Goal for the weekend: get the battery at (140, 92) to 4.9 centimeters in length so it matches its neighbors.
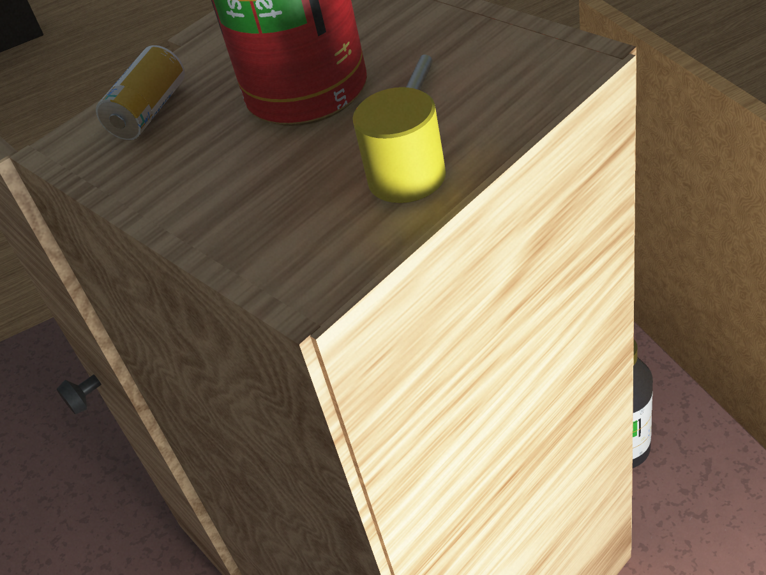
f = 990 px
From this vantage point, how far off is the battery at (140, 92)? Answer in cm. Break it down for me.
Physical size ≈ 5.5 cm
Opposite edges: (108, 131), (174, 54)
Apparent size = √((174 − 108)² + (131 − 54)²) = 101 px
Depth = focal length × physical size ÷ apparent size = 990 × 5.5 ÷ 101 = 53.9 cm
